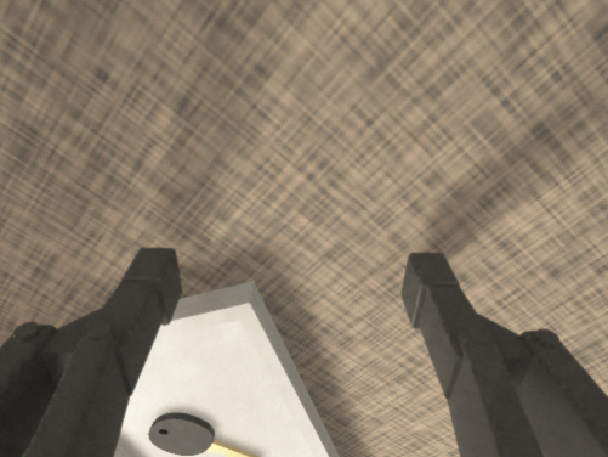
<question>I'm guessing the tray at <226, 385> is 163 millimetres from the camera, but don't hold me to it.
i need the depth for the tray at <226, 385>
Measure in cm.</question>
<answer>Roughly 15.5 cm.</answer>
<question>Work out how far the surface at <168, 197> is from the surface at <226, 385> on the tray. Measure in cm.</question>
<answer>Roughly 8 cm.</answer>
